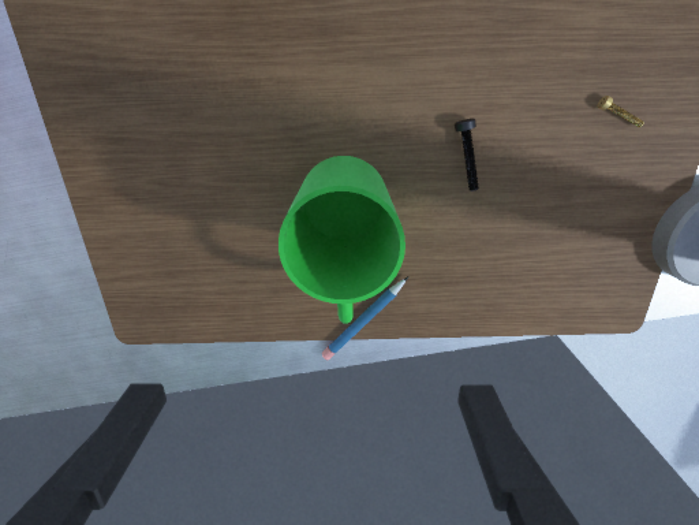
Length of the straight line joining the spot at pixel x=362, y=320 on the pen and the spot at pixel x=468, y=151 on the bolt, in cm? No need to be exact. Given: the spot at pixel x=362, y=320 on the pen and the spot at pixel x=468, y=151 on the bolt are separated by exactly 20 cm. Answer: 20 cm
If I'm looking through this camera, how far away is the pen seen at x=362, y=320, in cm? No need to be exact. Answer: 41 cm
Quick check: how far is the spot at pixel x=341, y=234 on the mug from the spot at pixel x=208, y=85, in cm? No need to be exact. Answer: 18 cm
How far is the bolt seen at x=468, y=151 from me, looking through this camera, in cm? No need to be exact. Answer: 33 cm
